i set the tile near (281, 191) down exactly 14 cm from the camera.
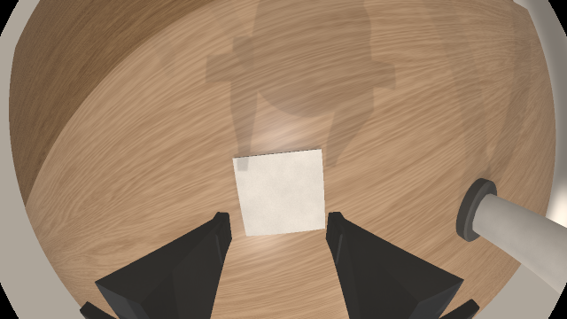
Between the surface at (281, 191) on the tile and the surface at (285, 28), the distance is 12.5 cm.
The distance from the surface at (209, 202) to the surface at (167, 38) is 14.6 cm.
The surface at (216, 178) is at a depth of 14.1 cm.
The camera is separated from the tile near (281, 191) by 14 cm.
